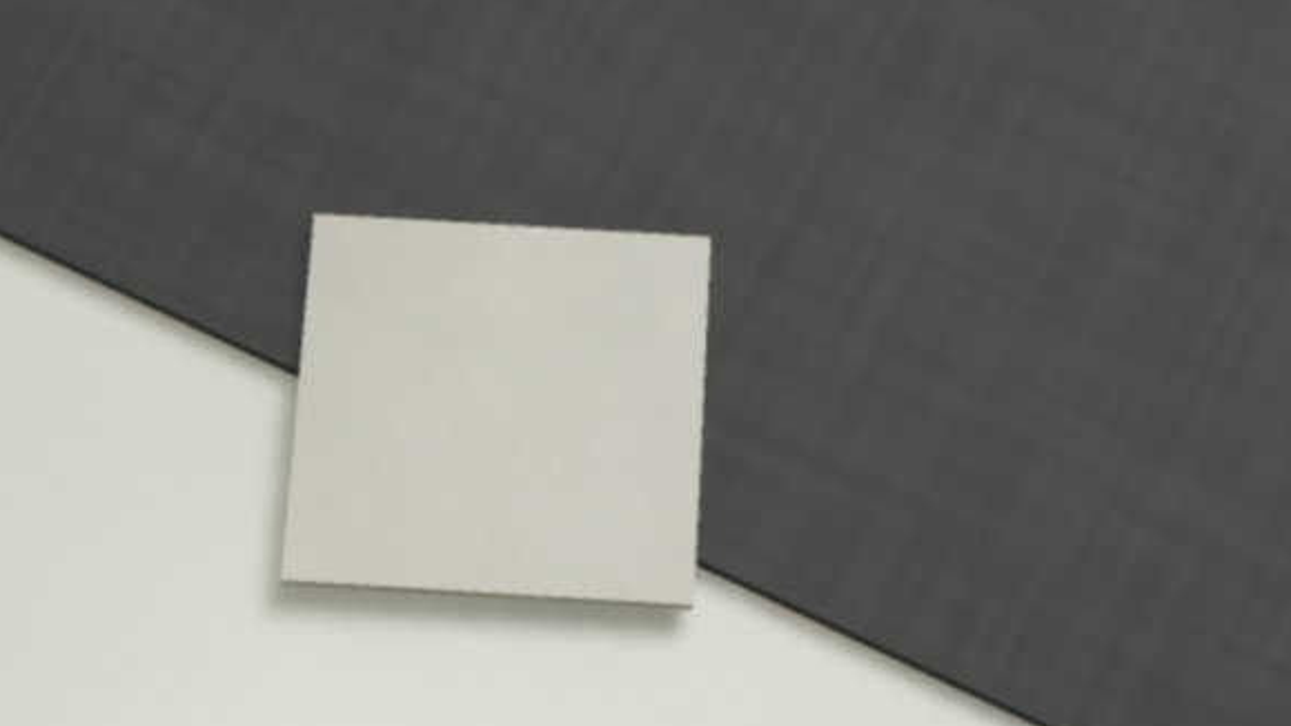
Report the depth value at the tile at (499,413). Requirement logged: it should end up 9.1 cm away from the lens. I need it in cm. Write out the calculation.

Actual span ≈ 5.6 cm
Edges: (298, 400), (700, 423)
Span in the image = √((700 - 298)² + (423 - 400)²) = 403 px
Focal length ≈ 4210 px
Depth = focal length · actual span / span in the image = 4210 · 5.6 / 403 = 58.5 cm
